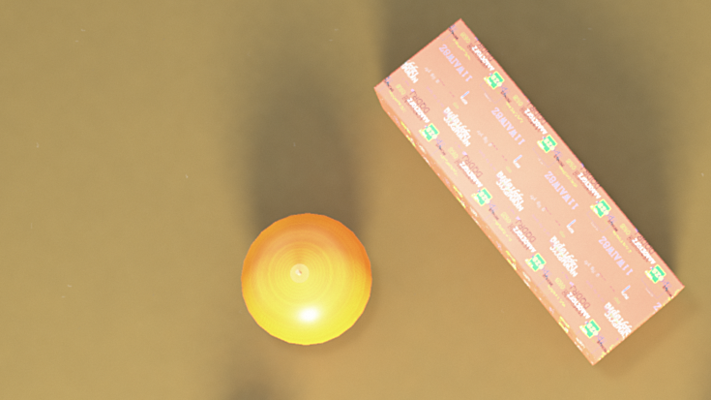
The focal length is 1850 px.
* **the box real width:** 7.2cm
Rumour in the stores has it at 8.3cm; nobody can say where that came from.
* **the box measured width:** 7.2cm
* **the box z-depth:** 112.6cm
